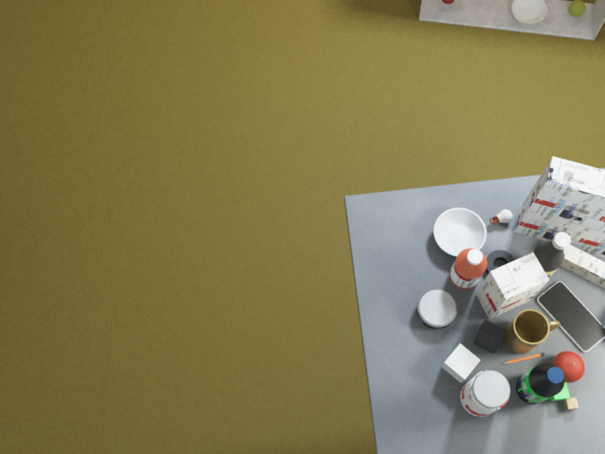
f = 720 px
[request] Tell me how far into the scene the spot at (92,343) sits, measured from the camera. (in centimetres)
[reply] 242
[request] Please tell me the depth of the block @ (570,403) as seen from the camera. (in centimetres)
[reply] 148
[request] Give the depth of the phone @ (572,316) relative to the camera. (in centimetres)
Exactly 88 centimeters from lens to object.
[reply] 88
